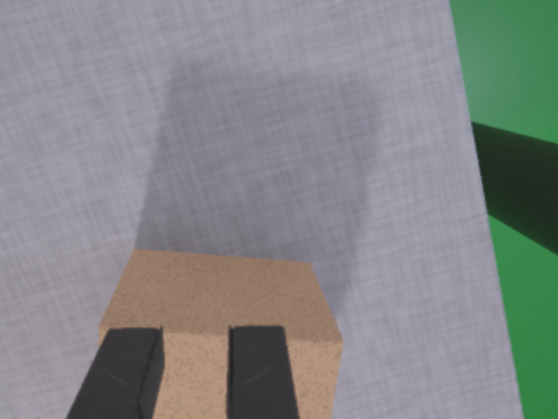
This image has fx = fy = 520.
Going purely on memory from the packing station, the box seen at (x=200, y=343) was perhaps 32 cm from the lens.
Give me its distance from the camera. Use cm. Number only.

16.6

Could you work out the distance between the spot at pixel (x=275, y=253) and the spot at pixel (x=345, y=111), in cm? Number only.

7

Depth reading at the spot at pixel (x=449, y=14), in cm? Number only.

21.3

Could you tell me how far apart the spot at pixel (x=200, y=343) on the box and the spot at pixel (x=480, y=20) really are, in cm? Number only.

94.5

